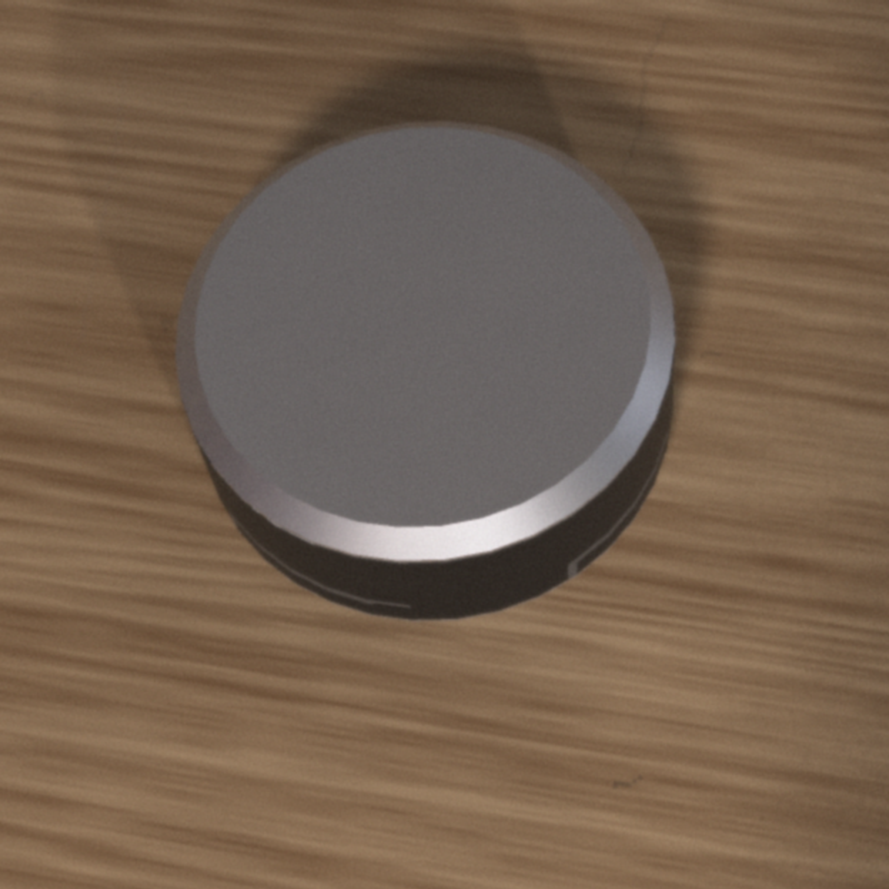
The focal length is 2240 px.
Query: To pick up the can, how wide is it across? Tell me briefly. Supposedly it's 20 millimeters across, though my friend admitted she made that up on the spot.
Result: Around 83 millimeters, I'd say.
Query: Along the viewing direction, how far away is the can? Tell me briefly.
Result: Somewhere near 373 millimeters.
